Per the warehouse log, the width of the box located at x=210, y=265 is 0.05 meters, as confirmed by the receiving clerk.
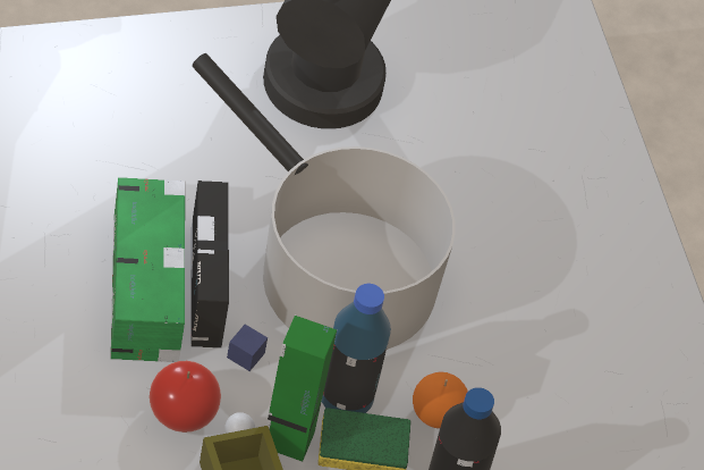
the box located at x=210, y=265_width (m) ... 0.05
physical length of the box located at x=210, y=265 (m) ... 0.23
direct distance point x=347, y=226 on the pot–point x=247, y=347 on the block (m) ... 0.29
